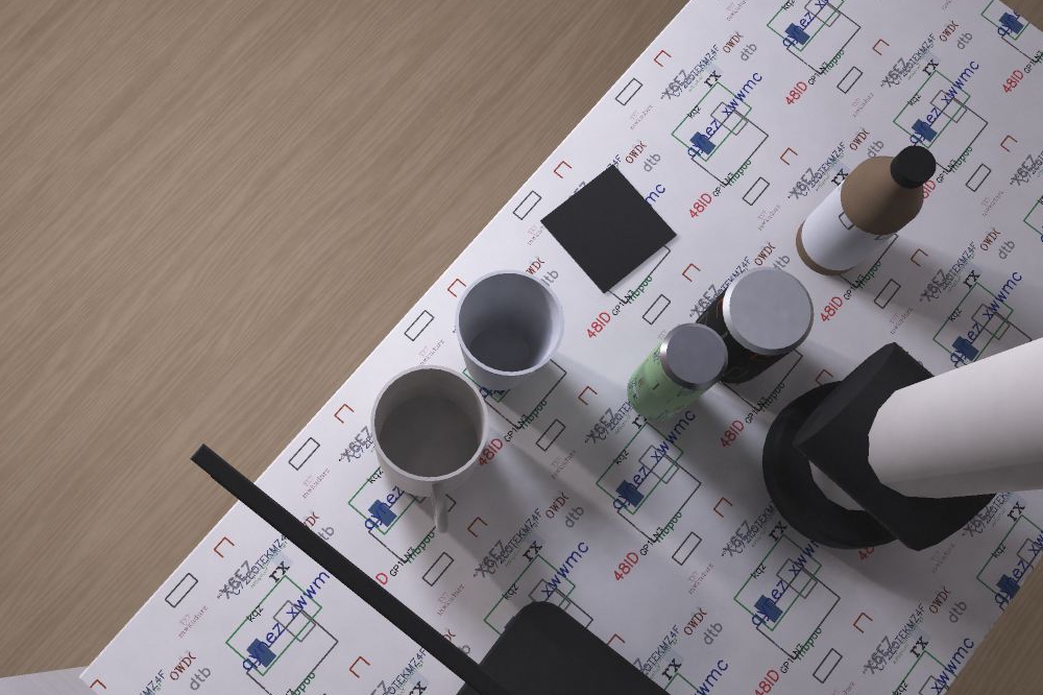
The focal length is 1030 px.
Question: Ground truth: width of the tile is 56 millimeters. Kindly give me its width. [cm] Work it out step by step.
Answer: Physical size: about 5.6 cm, as given
No estimate is needed, so the answer is 5.6 cm.
